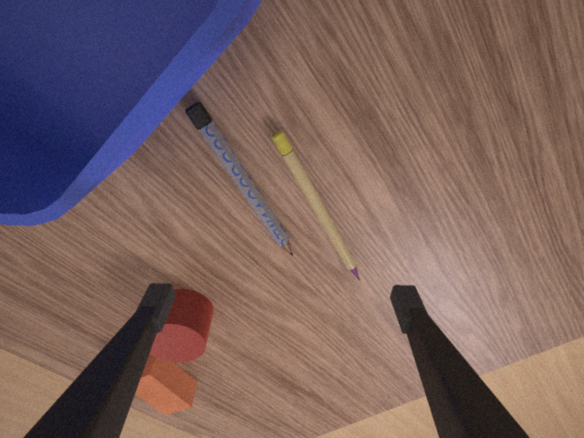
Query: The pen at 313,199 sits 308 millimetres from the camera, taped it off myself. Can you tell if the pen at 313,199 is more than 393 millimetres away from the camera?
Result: No.
